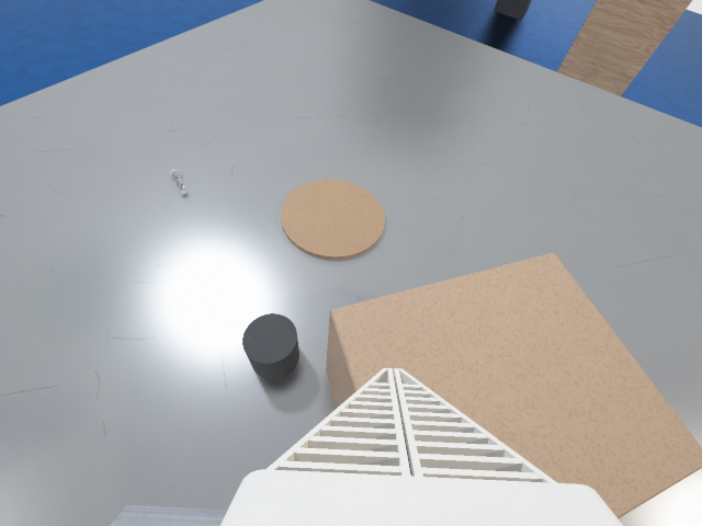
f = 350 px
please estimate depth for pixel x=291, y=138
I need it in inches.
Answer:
14.6
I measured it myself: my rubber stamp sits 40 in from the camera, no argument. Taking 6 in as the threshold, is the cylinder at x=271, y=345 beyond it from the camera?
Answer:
yes
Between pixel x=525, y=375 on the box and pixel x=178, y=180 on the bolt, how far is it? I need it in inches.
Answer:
12.1
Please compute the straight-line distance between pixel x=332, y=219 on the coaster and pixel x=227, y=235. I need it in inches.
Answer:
3.4
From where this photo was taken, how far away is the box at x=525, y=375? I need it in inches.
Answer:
5.9
